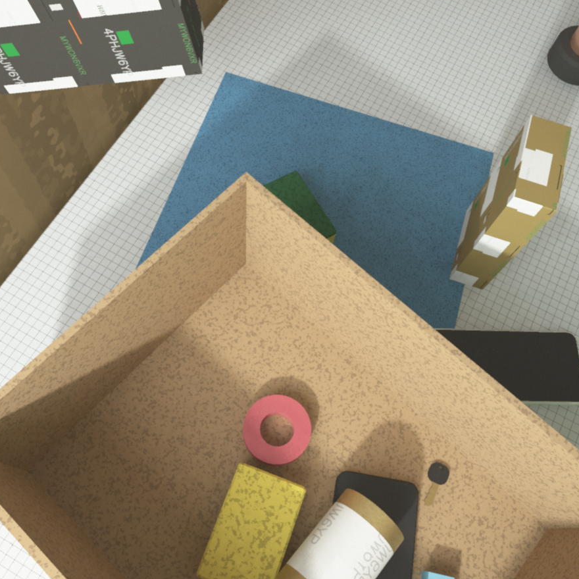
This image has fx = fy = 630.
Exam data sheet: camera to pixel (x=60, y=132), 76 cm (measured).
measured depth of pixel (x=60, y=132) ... 76 cm
